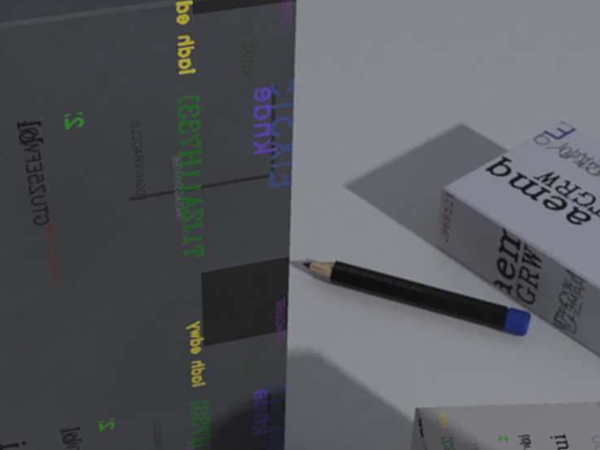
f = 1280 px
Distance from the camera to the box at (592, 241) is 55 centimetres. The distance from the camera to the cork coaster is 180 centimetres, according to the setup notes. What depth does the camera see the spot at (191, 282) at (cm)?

~38 centimetres.

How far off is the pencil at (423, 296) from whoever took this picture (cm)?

~55.7 centimetres.

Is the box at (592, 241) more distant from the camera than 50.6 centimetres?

Yes.

